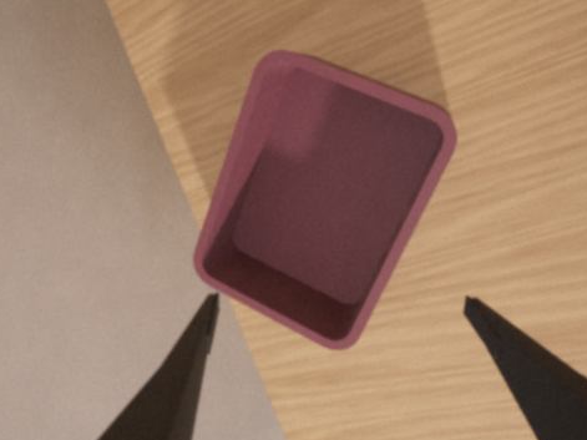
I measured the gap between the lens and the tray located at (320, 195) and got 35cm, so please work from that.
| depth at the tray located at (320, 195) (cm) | 35 |
